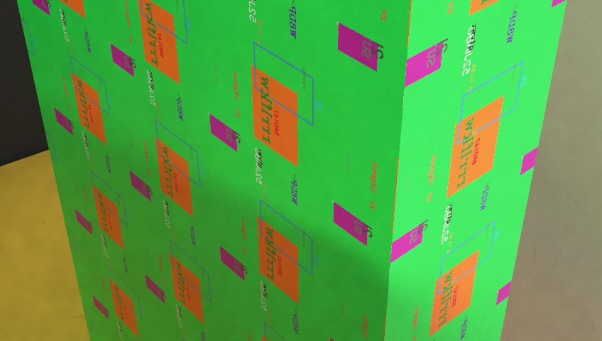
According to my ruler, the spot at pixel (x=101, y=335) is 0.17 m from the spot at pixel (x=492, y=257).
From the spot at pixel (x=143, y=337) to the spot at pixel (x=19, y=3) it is 0.11 m.
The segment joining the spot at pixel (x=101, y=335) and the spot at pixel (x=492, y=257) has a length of 0.17 m.
